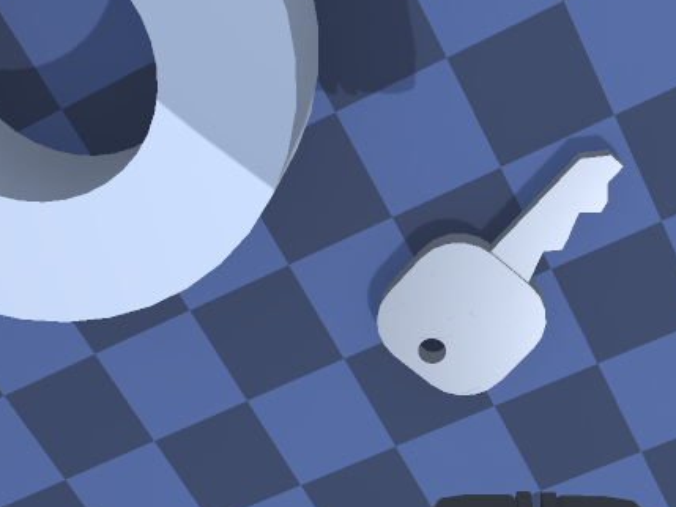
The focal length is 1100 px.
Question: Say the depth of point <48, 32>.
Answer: 14.7 cm.

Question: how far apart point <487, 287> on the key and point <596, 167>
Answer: 2.2 cm.

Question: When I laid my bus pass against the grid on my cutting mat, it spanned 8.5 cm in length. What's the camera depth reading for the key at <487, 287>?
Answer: 14.9 cm.

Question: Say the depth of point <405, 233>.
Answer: 15.1 cm.

